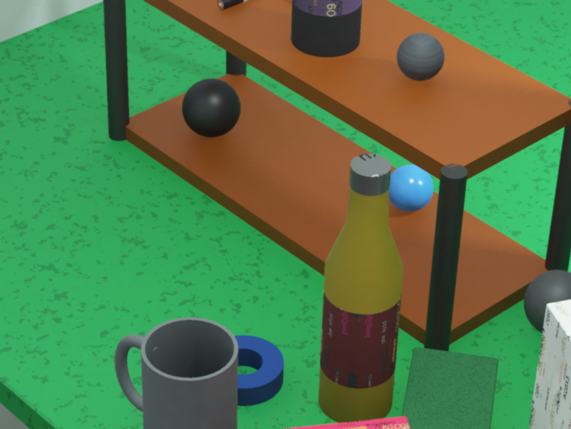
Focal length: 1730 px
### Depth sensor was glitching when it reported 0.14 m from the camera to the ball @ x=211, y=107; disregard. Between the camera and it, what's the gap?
1.64 m

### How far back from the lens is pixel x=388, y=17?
1.54 m

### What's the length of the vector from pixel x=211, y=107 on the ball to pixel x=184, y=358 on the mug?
0.37 m

